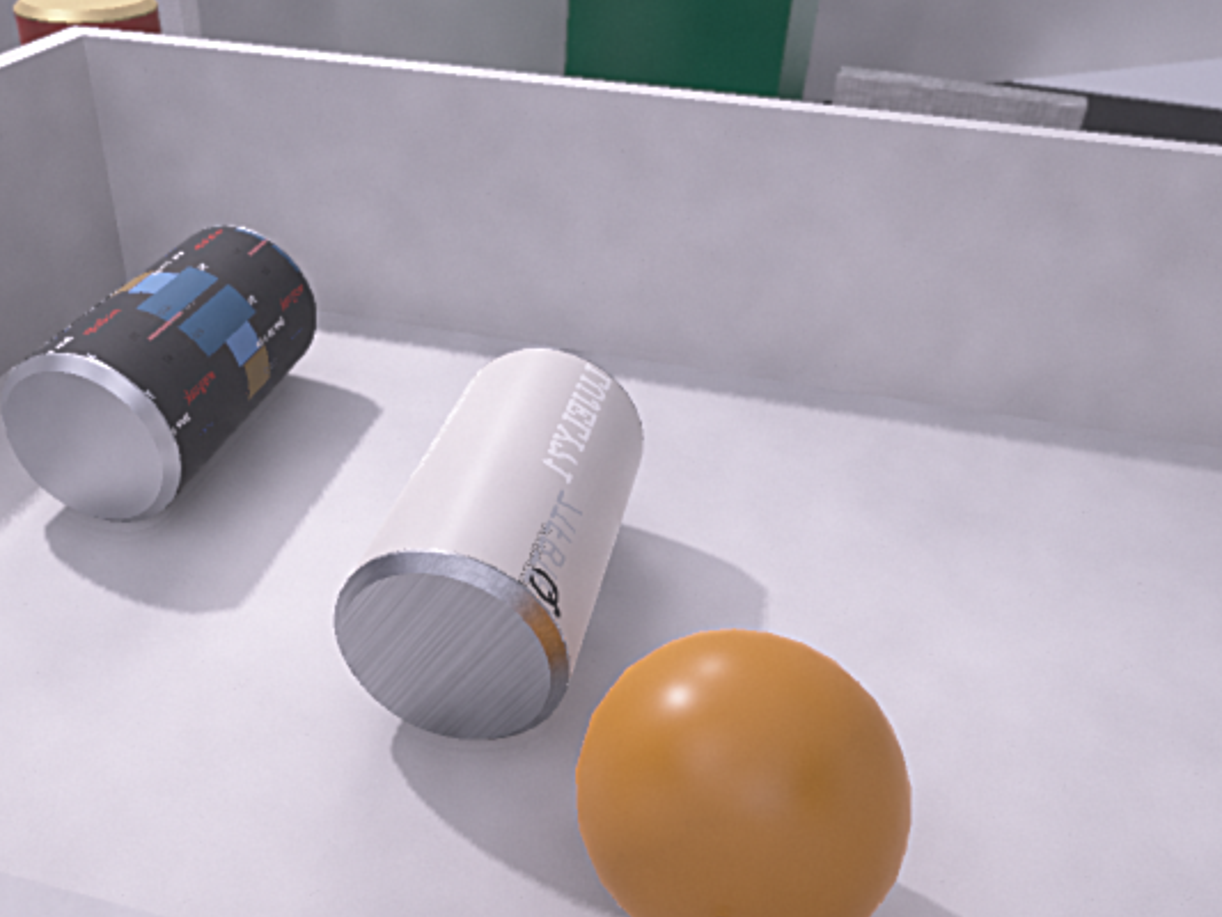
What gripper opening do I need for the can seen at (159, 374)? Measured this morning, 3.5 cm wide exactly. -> 3.5 cm
